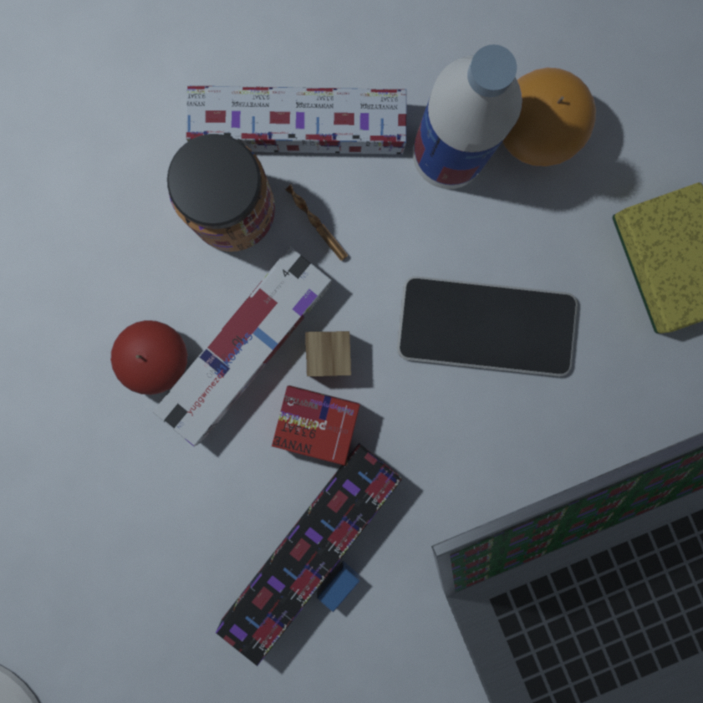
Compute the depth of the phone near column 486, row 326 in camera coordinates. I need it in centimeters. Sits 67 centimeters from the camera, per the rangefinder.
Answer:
67 centimeters
